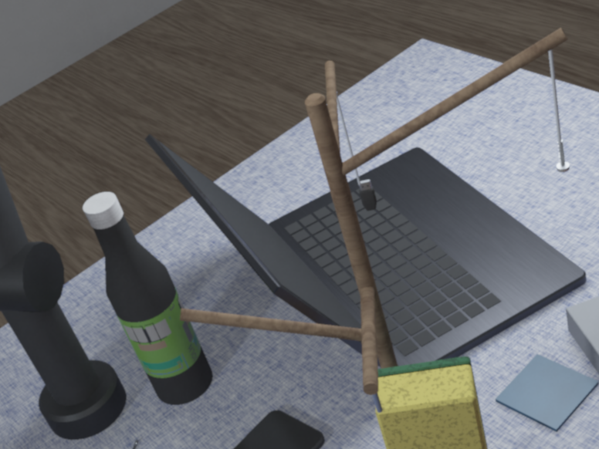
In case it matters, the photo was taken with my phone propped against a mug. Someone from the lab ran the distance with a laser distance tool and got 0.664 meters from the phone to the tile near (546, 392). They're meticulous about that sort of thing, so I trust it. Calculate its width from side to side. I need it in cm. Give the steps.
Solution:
Distance from the camera ≈ 66.4 cm (as stated)
Edges: (516, 376), (578, 407)
Size in pixels = √((578 − 516)² + (407 − 376)²) = 69 px
Focal length ≈ 1020 px
Real size = distance from the camera × size in pixels / focal length = 66.4 × 69 / 1020 = 4.5 cm
